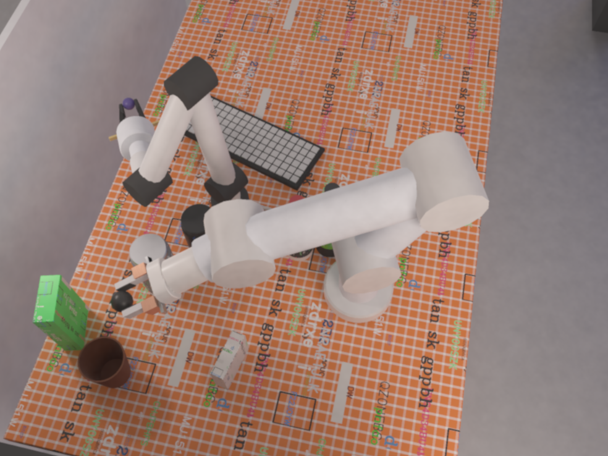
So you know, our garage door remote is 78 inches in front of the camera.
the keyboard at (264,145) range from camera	58.6 inches
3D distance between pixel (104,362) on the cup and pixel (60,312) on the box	6 inches
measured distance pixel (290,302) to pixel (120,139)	19 inches
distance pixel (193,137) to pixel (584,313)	58.4 inches
